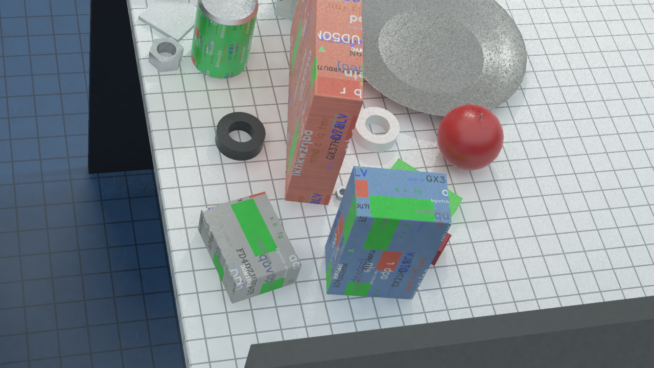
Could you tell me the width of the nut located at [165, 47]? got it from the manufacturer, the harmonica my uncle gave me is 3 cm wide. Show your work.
Distance ≈ 140.4 cm
Endpoints: (149, 52), (182, 56)
Apparent span = √((182 - 149)² + (56 - 52)²) = 33 px
Focal length ≈ 1120 px
Actual span = distance · apparent span / focal length = 140.4 · 33 / 1120 = 4.1 cm
